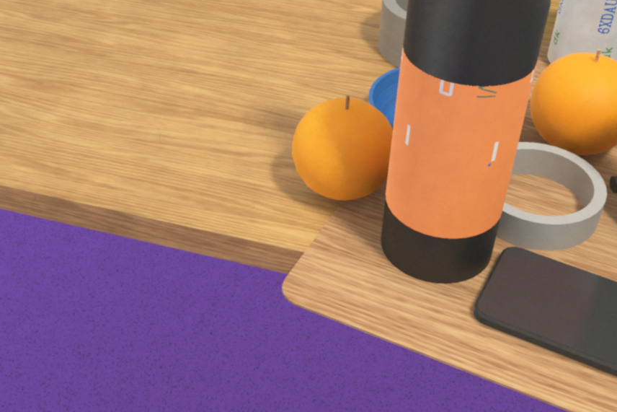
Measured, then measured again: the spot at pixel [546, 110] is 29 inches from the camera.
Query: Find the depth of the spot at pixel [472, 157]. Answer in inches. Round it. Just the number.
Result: 22
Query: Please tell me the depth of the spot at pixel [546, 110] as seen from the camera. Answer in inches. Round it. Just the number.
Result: 29
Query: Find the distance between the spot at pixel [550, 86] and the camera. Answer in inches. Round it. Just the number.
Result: 29
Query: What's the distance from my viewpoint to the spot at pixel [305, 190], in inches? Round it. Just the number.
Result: 29
